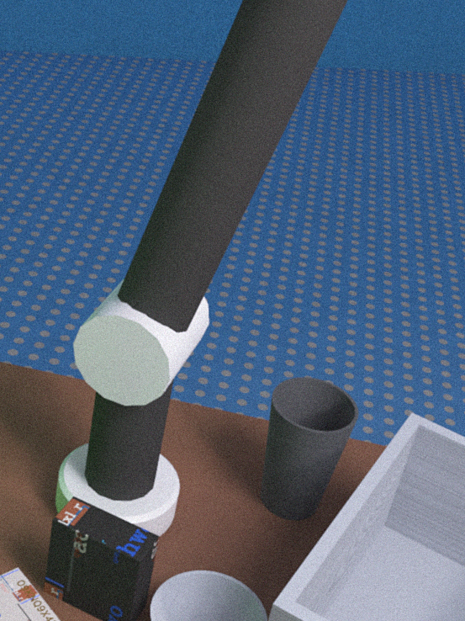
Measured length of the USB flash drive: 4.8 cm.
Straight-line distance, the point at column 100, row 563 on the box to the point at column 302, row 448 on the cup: 19.9 cm.
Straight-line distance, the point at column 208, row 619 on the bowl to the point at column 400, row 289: 234.6 cm.
